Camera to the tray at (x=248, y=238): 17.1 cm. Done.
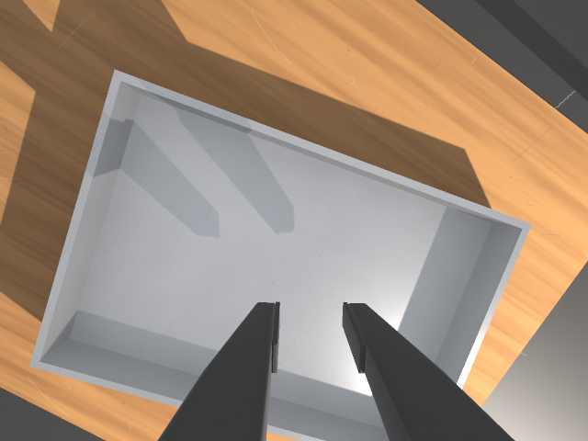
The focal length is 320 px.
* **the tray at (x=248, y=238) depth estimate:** 17.1 cm
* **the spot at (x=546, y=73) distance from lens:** 17.6 cm
